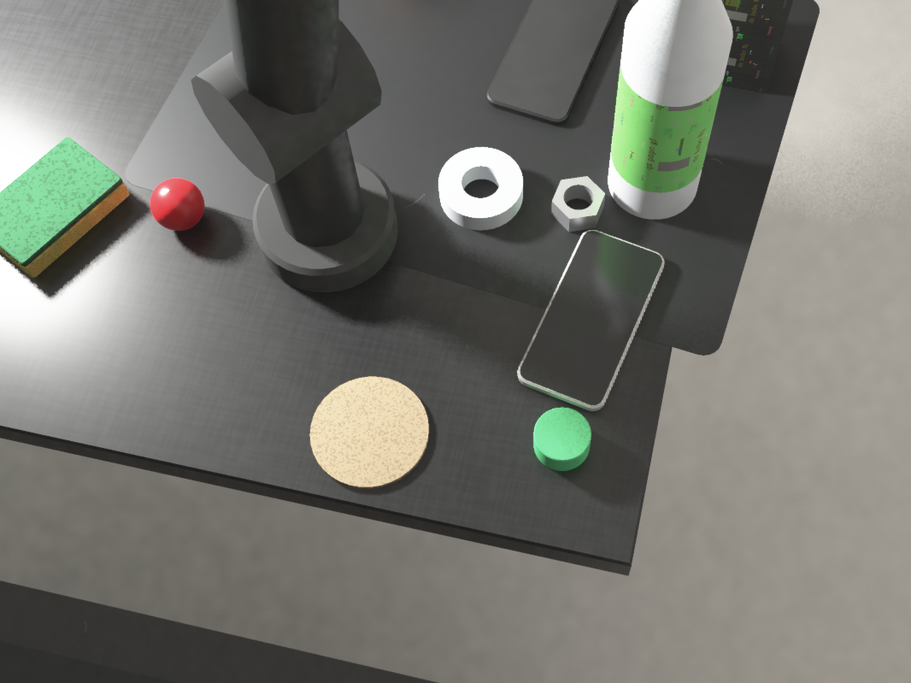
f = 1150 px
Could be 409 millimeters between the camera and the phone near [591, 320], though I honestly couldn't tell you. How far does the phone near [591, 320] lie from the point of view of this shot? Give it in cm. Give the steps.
Actual span ≈ 7.1 cm
Edge pixels: (551, 301), (633, 337)
Apparent span = √((633 - 551)² + (337 - 301)²) = 90 px
Distance = focal length · actual span / apparent span = 1150 · 7.1 / 90 = 90.7 cm
